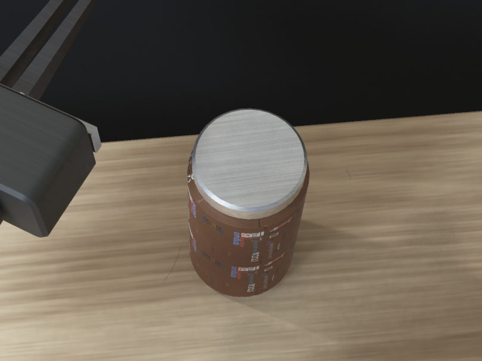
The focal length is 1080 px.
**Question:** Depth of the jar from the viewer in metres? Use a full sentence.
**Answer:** The jar has a depth from the camera of 0.631 m.

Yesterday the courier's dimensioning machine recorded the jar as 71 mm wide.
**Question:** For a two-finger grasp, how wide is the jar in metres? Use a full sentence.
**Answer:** The width across the jar works out to 0.071 m.

